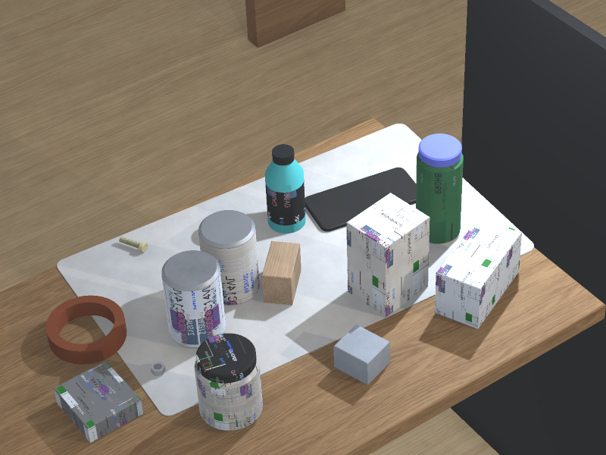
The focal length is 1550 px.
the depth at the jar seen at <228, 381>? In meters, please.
Around 1.83 m.

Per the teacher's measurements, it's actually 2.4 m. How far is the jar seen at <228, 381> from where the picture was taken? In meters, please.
2.4 m.

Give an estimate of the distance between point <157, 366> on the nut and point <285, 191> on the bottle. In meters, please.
Around 0.4 m.

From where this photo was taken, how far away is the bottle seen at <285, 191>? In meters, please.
Around 2.76 m.

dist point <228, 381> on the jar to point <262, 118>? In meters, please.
Around 2.46 m.

